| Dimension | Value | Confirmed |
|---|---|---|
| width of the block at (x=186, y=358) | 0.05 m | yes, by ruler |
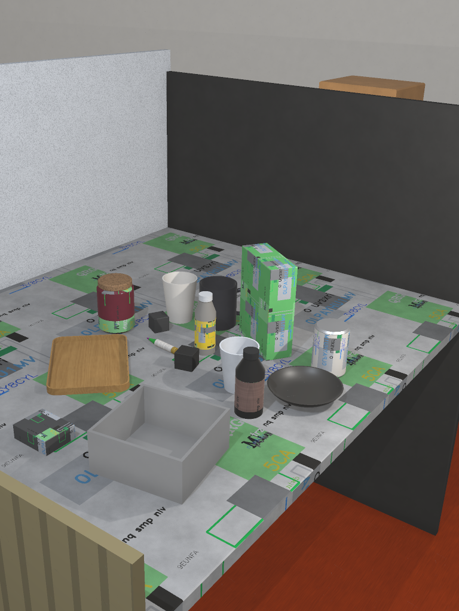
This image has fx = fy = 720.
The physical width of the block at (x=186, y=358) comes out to 0.05 m.
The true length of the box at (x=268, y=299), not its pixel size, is 0.24 m.
